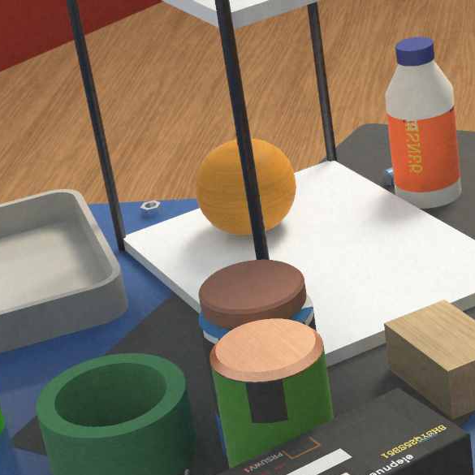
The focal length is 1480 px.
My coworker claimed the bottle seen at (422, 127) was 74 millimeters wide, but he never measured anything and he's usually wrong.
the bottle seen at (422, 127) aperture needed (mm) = 53
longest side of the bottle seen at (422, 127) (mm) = 141
